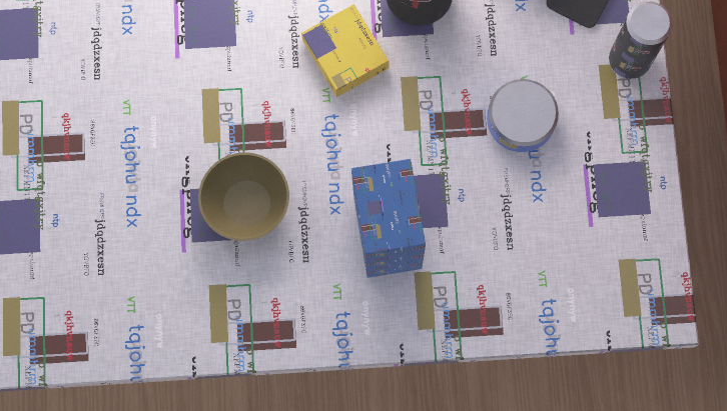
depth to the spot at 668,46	2.57 m
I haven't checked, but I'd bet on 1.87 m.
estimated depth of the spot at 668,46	2.57 m
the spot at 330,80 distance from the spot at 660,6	0.4 m
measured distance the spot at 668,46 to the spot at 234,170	1.2 m
